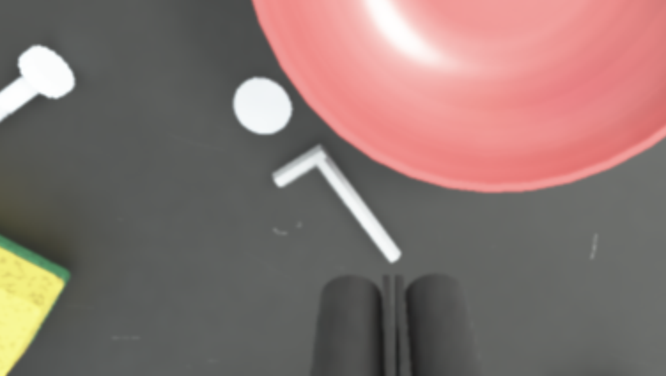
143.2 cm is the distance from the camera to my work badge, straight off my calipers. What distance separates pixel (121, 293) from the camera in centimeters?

29.6 cm

